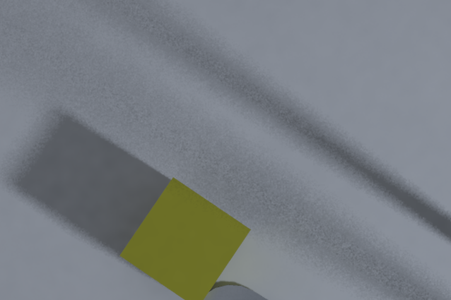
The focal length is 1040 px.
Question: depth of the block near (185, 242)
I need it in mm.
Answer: Around 363 mm

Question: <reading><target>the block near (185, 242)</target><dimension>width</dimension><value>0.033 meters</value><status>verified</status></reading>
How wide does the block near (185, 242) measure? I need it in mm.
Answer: 33 mm

